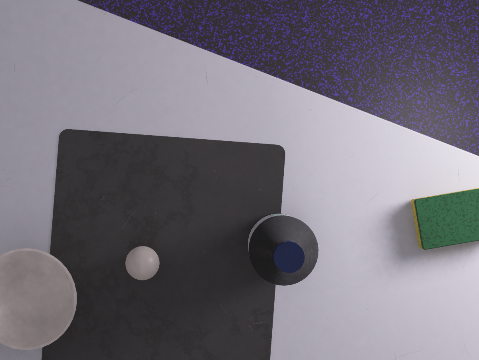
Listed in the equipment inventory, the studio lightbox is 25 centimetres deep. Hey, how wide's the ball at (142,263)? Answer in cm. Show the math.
Depth ≈ 119.7 cm
Edges: (130, 275), (154, 251)
Span in pixels = √((154 - 130)² + (275 - 251)²) = 34 px
Focal length ≈ 960 px
Physical span = depth × span in pixels / focal length = 119.7 × 34 / 960 = 4.2 cm
